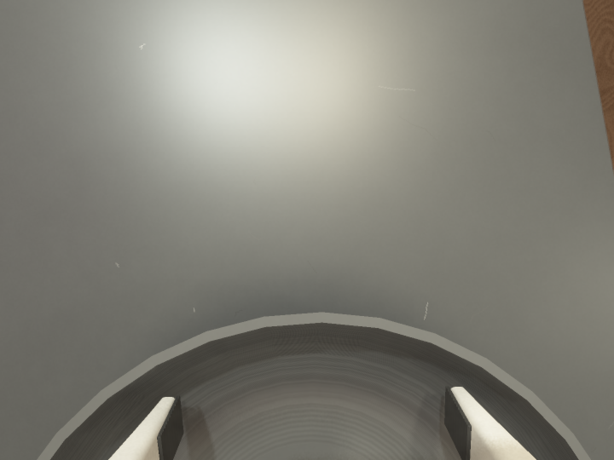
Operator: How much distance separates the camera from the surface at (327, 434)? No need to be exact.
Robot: 18 centimeters
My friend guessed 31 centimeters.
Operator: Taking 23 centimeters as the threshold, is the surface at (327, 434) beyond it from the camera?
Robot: no
